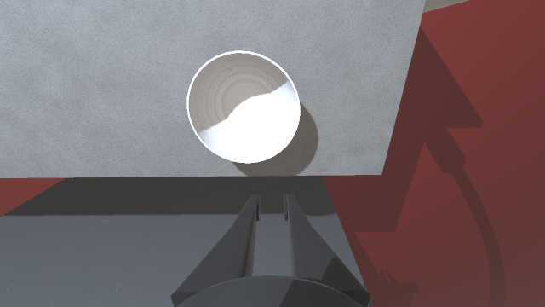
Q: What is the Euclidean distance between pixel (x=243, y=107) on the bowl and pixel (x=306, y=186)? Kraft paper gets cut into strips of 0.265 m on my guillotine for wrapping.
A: 0.715 m.
